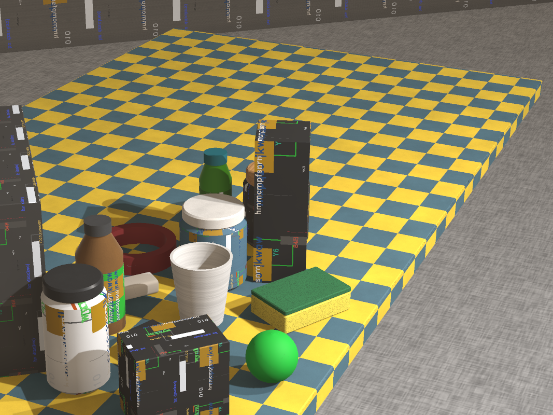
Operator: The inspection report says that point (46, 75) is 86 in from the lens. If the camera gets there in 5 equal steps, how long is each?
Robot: 17.2 in
